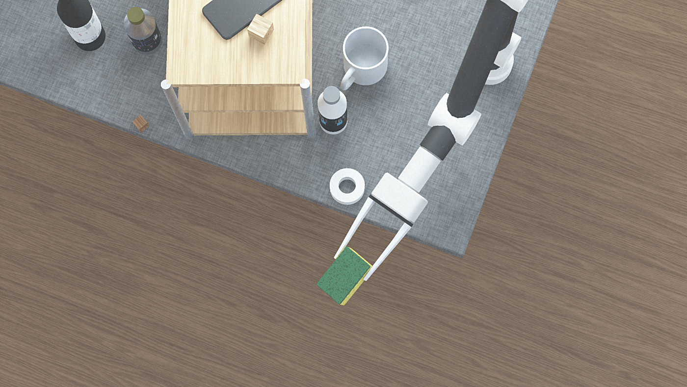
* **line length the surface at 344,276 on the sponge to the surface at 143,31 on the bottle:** 0.59 m
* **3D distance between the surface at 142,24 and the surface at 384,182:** 0.54 m
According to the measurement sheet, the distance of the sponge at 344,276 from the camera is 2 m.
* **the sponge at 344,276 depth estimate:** 2 m
